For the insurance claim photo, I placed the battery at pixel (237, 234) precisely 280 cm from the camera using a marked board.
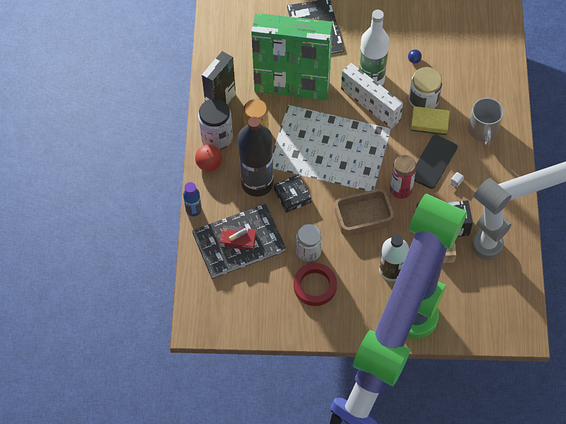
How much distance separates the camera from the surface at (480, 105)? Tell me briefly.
296 cm.
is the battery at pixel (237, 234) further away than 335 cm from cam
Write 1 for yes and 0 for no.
0
